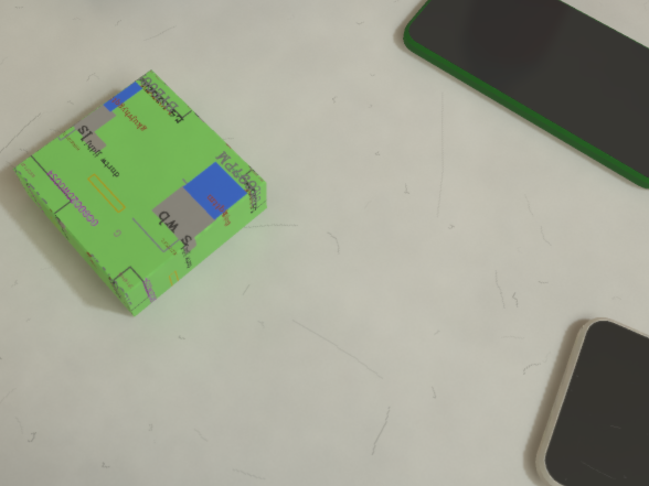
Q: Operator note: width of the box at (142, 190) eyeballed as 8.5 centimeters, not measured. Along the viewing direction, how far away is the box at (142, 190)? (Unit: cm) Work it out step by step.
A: Actual size: about 8.0 cm
Edge pixels: (72, 244), (211, 129)
Apparent size = sqrt((211 - 72)^2 + (244 - 129)^2) = 180 px
Focal length: about 850 px
Distance = focal length * actual size / apparent size = 850 * 8.0 / 180 = 37.8 cm
